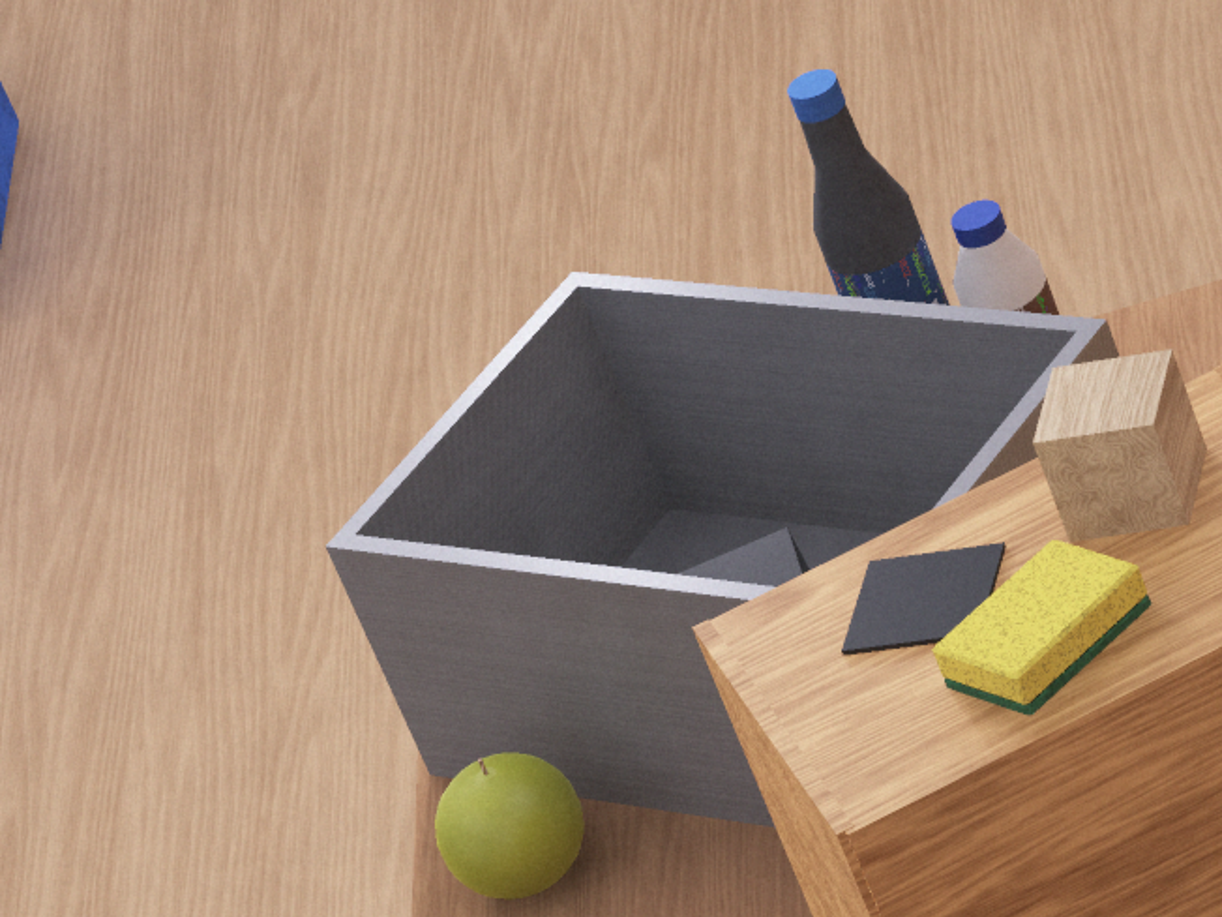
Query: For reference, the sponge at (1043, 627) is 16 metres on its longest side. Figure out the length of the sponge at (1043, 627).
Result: I think there's been a mix-up: it looks like 0.1 metres, not 16 metres.
